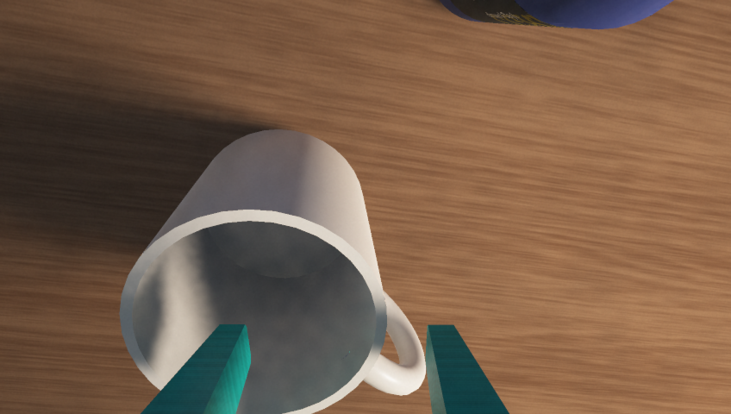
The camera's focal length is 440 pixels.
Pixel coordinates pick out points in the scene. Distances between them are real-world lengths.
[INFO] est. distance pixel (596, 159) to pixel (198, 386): 17.9cm
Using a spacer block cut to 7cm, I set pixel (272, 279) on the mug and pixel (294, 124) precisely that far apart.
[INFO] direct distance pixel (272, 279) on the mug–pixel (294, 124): 7cm
